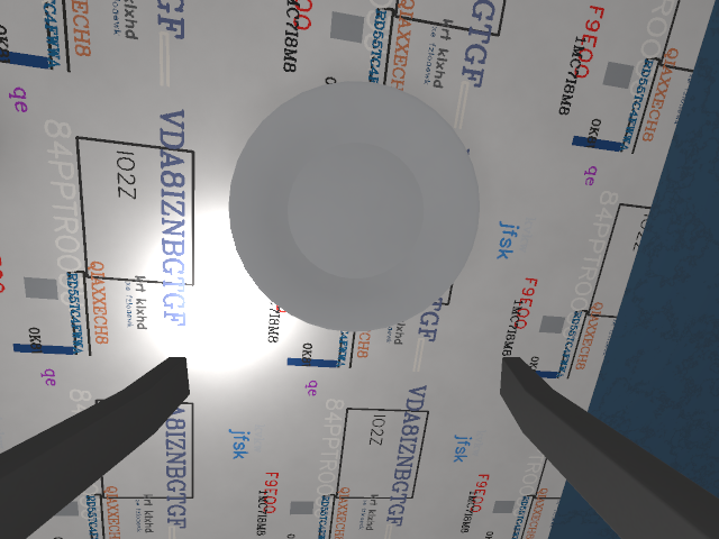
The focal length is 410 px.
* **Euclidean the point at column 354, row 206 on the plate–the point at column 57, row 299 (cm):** 28.7
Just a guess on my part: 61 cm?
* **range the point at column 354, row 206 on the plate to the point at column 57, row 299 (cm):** 28.7
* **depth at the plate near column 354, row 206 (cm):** 38.4
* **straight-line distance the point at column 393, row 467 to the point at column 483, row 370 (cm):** 15.8
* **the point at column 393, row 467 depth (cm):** 48.1
